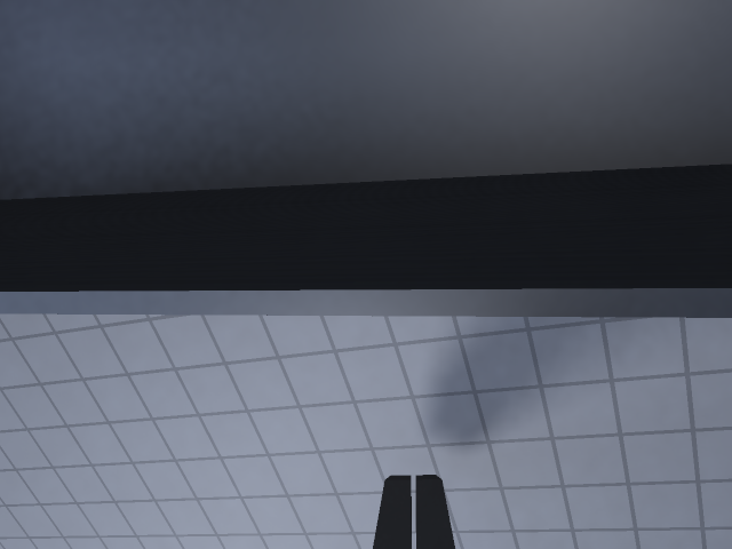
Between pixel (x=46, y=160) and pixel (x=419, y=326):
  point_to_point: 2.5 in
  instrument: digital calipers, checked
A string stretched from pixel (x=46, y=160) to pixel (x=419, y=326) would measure 2.5 in.
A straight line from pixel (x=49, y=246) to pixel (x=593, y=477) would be 3.6 in long.
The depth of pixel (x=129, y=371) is 4.8 in.
